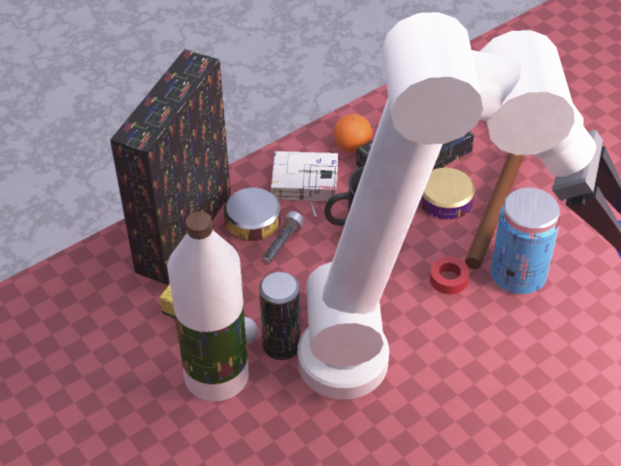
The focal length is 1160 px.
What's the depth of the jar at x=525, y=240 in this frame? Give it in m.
1.6 m

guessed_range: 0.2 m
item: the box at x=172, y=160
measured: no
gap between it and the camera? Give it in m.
1.6 m

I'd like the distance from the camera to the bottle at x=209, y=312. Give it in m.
1.4 m

